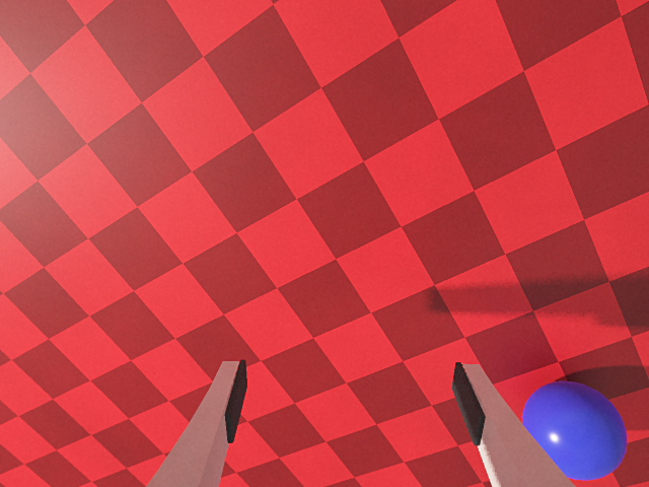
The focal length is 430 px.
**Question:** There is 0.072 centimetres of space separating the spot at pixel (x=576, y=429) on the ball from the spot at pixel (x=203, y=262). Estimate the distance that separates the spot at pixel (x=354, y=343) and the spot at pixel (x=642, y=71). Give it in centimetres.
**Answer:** 15.4 centimetres.

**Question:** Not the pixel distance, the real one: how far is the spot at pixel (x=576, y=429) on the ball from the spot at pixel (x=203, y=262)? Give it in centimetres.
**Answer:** Roughly 17.1 centimetres. The 0.072 centimetres figure must have the wrong number or unit.

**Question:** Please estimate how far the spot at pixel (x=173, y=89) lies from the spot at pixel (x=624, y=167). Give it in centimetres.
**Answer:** 17.1 centimetres.

